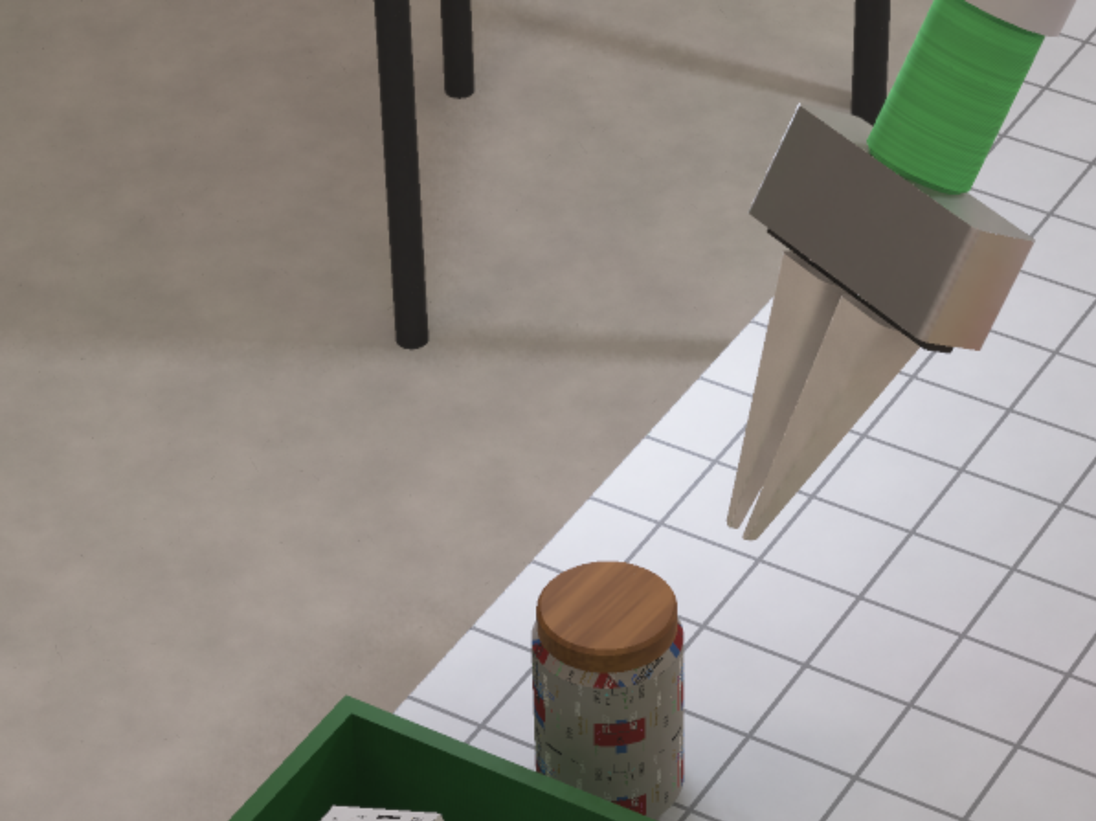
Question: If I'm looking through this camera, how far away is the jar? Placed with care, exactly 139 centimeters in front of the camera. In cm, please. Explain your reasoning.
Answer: Depth = 139.0 cm (your figure)
There's nothing to calculate: the depth is 139.0 cm.
